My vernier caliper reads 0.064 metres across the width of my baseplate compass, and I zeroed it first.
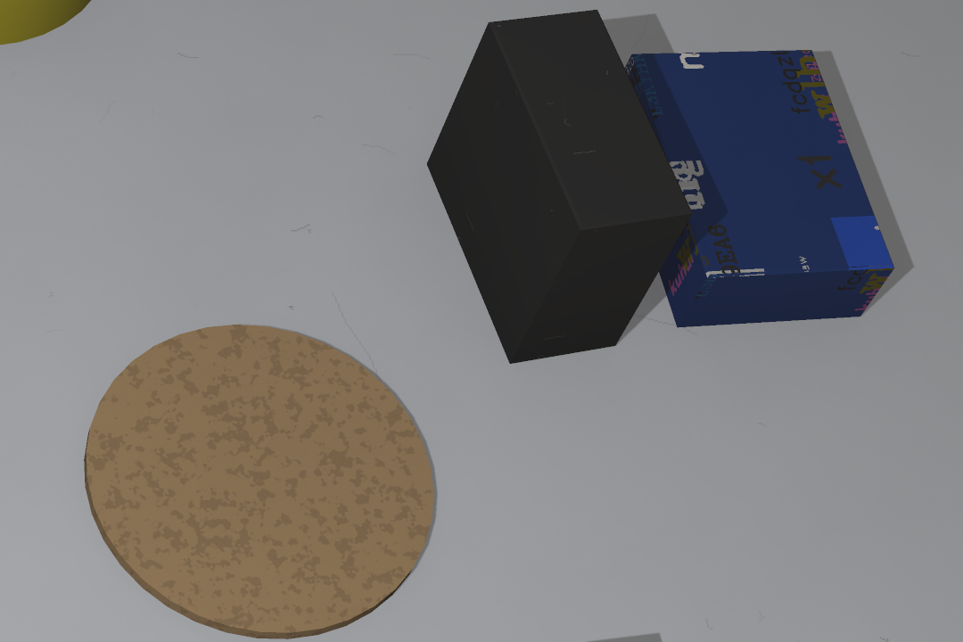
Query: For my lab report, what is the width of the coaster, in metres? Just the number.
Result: 0.104
